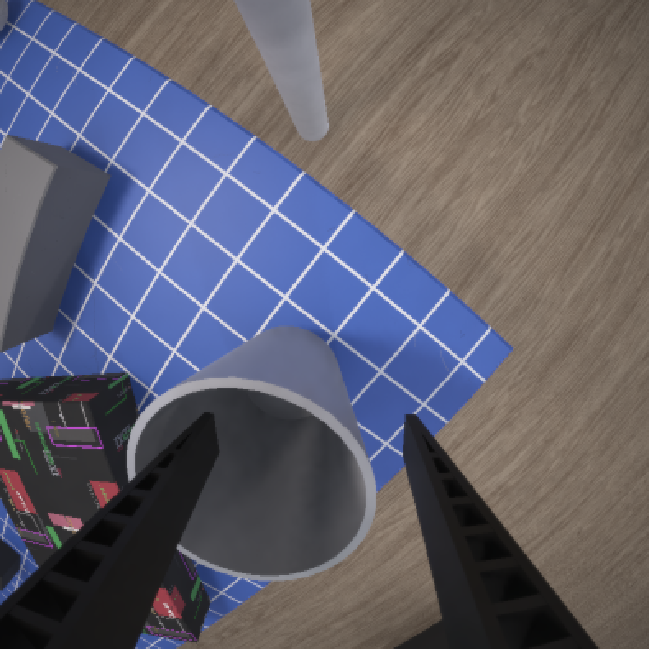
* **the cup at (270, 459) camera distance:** 7.2 inches
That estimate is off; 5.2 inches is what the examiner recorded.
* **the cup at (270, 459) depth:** 5.2 inches
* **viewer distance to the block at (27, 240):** 4.3 inches
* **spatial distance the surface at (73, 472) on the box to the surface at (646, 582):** 79.9 inches
